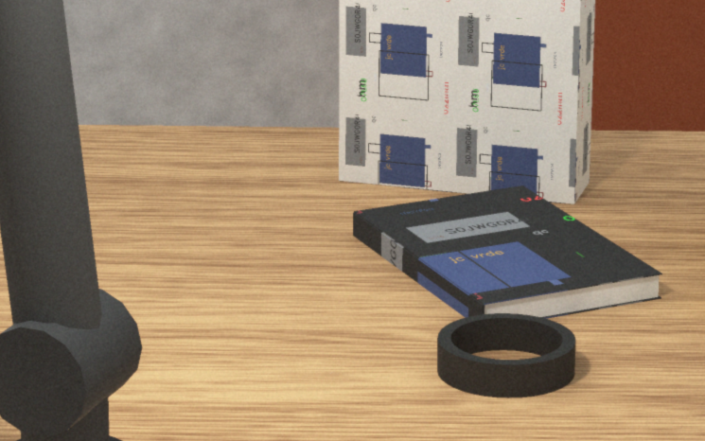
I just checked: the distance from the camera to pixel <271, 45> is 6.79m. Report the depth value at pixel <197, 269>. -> about 3.11m
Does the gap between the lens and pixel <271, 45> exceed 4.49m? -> yes
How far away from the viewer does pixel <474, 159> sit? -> about 3.32m
